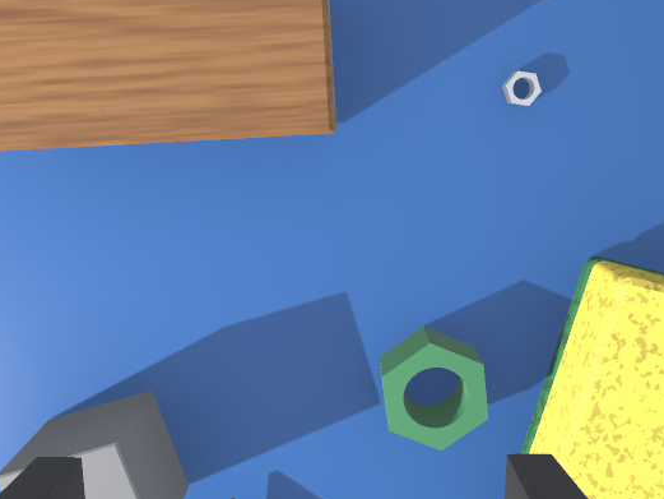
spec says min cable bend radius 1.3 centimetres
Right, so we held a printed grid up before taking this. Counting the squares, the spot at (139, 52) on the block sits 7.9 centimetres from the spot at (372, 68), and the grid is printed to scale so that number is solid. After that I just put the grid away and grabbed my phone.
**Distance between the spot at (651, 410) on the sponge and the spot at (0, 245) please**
21.3 centimetres

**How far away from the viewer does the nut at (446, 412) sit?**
22.2 centimetres

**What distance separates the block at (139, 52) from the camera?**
15.5 centimetres

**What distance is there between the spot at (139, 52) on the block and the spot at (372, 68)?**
7.9 centimetres

